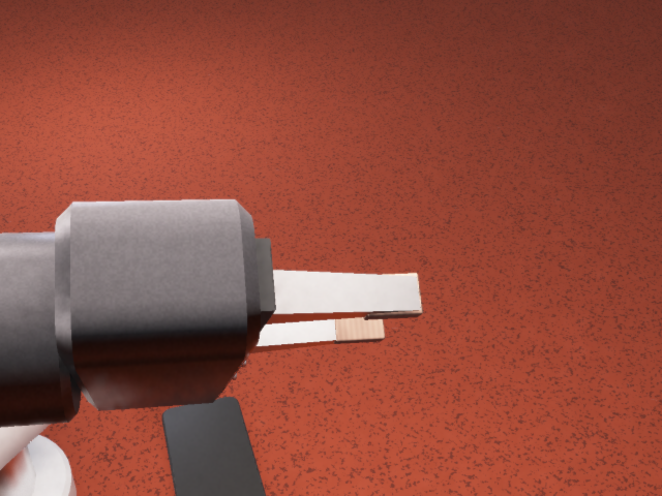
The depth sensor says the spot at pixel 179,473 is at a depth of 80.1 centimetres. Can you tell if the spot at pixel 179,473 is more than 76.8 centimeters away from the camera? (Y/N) Y.
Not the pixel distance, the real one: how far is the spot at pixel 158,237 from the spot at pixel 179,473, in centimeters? 59.5 centimeters.
